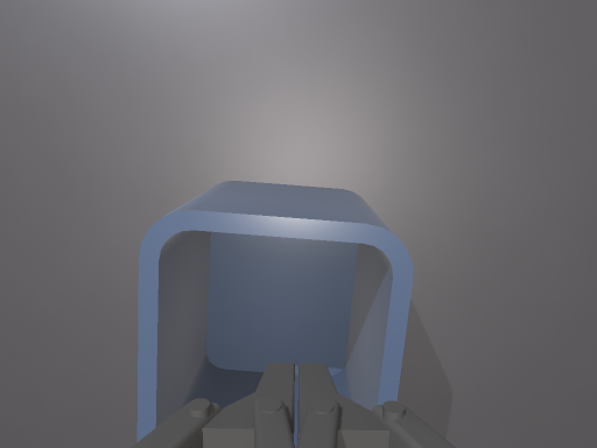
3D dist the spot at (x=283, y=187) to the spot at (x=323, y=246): 1.4 inches.
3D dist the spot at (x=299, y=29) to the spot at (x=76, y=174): 4.8 inches.
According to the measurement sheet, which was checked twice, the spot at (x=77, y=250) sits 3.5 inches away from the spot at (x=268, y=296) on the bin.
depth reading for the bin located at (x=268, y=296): 8.2 inches.
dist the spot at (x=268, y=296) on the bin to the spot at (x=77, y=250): 3.5 inches.
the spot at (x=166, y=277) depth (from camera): 5.3 inches.
